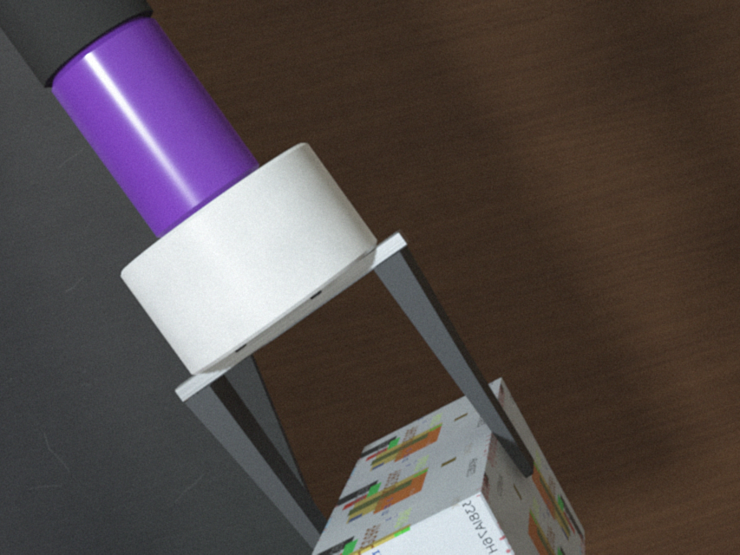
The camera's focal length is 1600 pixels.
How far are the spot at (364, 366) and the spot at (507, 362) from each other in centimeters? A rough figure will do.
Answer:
around 15 cm
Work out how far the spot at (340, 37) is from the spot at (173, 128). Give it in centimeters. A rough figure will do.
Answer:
around 142 cm
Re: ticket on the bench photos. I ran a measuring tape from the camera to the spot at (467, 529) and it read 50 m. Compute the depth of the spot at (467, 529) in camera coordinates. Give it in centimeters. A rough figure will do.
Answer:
Roughly 50 cm. The 50 m figure must have the wrong number or unit.
